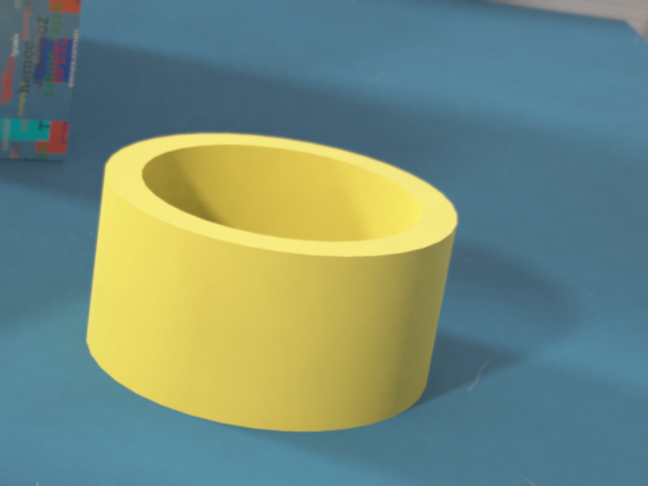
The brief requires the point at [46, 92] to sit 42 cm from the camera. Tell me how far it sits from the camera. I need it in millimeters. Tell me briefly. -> I'd estimate 581 millimetres.
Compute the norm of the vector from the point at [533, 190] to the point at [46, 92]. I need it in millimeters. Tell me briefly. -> That's roughly 193 millimetres.
